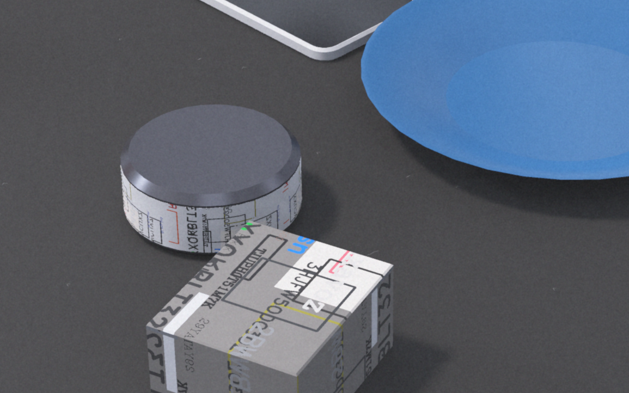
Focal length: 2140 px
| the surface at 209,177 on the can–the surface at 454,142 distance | 0.13 meters |
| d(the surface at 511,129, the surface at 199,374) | 0.27 meters |
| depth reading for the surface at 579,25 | 1.15 meters |
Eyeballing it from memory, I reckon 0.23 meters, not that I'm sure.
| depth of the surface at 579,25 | 1.15 meters |
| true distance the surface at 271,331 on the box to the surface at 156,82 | 0.28 meters |
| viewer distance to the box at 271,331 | 0.87 meters |
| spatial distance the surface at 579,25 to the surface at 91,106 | 0.27 meters |
